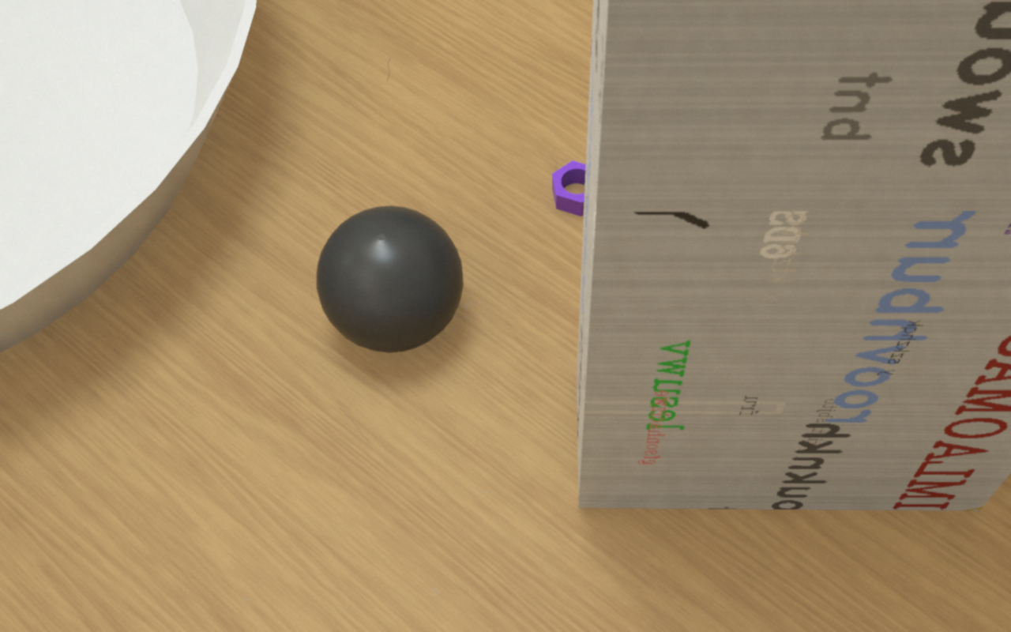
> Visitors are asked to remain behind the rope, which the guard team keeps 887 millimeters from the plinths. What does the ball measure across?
35 millimeters.
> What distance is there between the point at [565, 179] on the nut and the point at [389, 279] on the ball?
74 millimeters.
